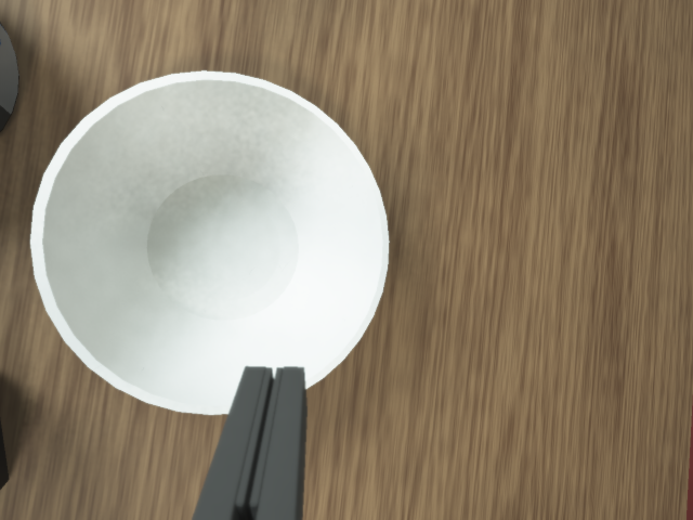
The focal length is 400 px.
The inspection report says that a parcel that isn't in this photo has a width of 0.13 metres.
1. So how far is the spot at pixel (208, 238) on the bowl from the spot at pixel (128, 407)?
About 0.079 metres.
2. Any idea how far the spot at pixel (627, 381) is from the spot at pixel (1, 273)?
About 0.372 metres.
